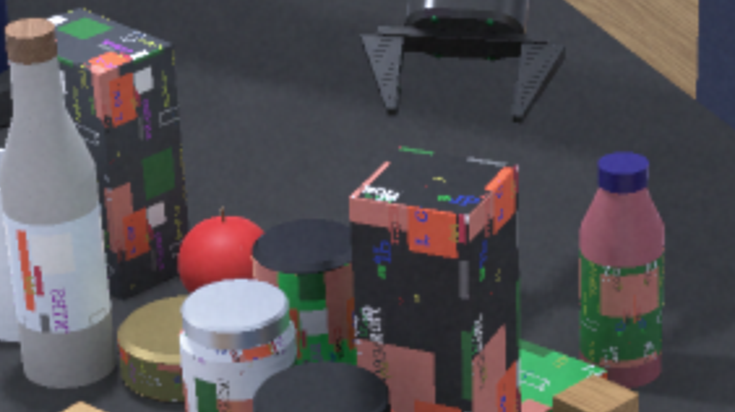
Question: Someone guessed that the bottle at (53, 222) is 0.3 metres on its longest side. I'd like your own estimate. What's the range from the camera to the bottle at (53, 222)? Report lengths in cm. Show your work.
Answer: Real size ≈ 23.6 cm
Opposite edges: (29, 18), (70, 386)
Size in the image = sqrt((70 - 29)^2 + (386 - 18)^2) = 370 px
Focal length ≈ 2570 px
Distance from the camera = focal length * real size / size in the image = 2570 * 23.6 / 370 = 163.9 cm
